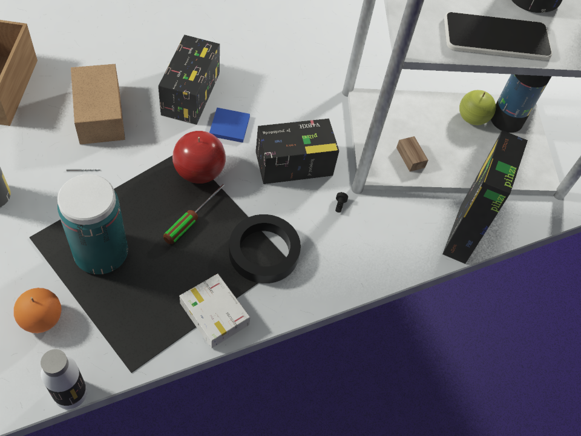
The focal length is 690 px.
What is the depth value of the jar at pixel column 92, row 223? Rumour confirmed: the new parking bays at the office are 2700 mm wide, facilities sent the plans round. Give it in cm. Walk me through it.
True span ≈ 7.6 cm
Edge pixels: (65, 233), (121, 214)
Apparent span = √((121 - 65)² + (233 - 214)²) = 59 px
Depth = focal length × true span / apparent span = 690 × 7.6 / 59 = 88.9 cm
